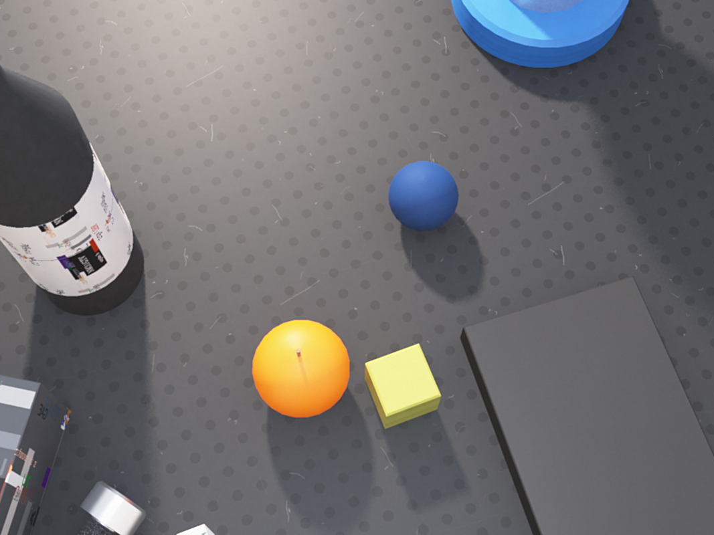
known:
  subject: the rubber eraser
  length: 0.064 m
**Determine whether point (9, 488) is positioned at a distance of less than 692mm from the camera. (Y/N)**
Y

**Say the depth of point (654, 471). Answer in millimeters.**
644

